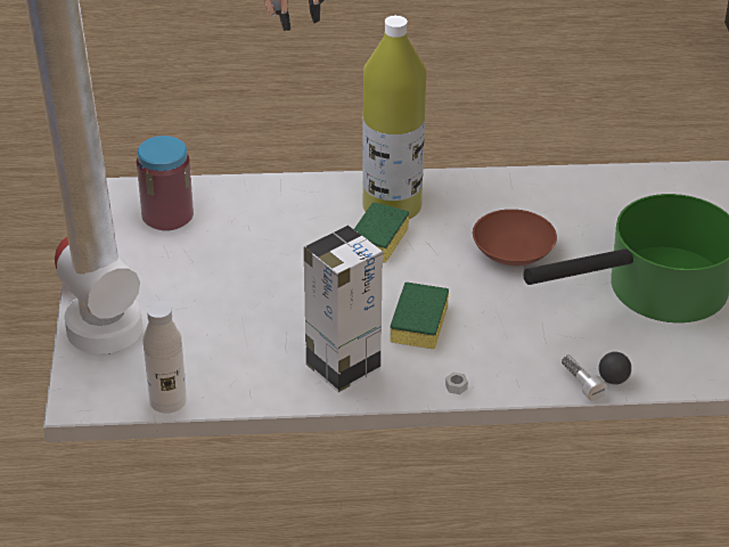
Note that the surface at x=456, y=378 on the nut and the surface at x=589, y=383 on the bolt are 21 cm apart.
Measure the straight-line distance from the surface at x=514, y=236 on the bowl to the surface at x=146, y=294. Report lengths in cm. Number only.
65
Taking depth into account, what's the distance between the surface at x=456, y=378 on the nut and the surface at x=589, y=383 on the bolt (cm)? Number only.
21
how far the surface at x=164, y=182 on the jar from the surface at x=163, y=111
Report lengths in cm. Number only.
235
